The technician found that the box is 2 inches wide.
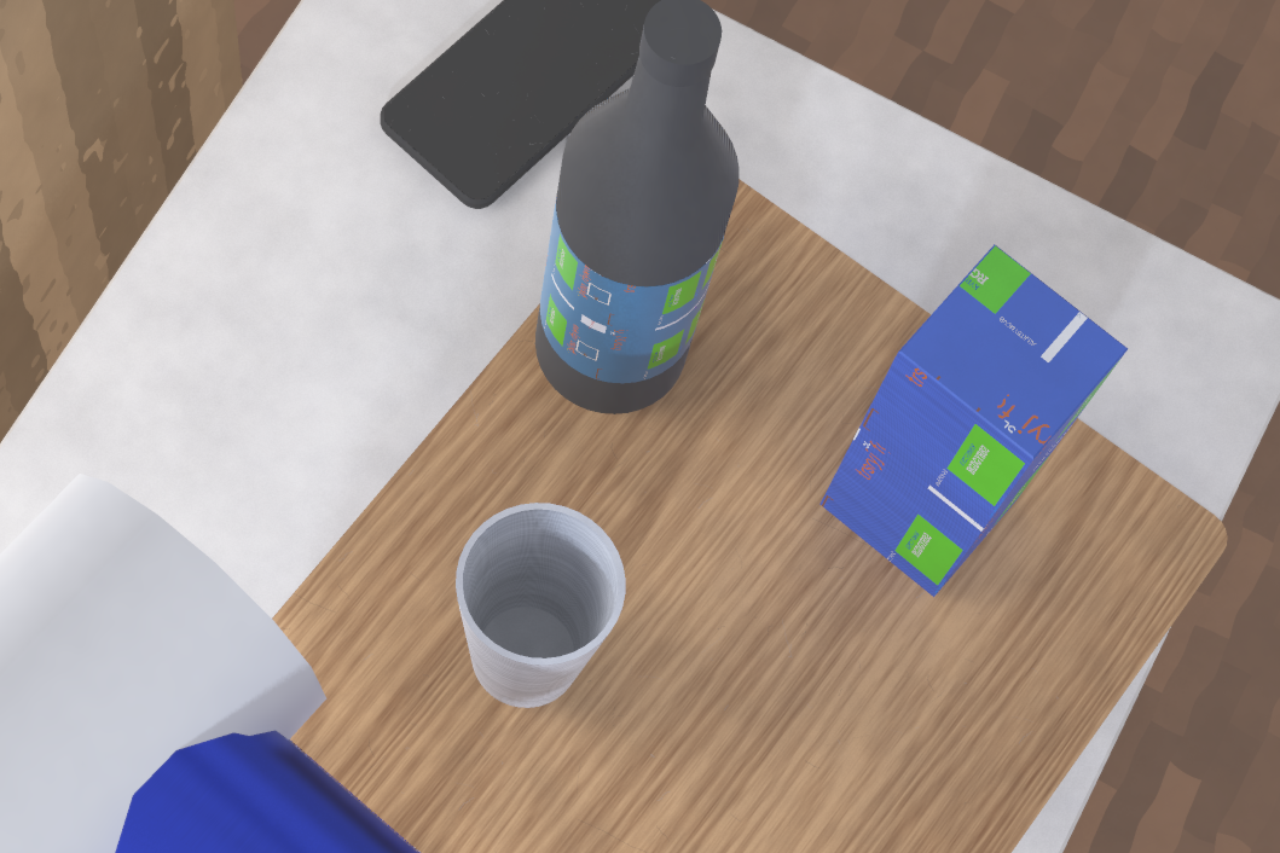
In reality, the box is 2 inches wide.
